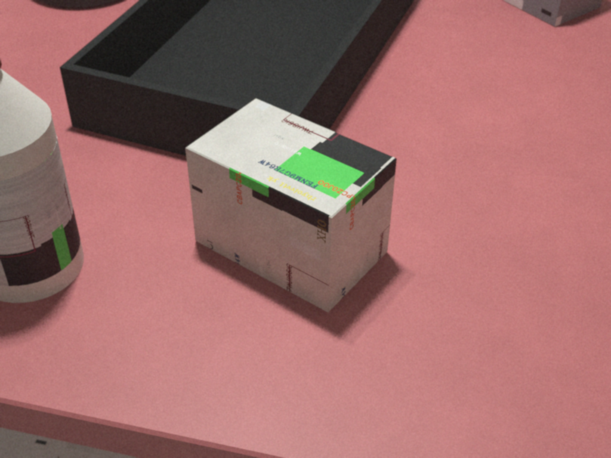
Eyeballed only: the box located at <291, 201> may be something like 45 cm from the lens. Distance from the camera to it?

48 cm

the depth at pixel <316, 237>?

49 cm

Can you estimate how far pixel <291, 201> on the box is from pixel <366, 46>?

27 cm

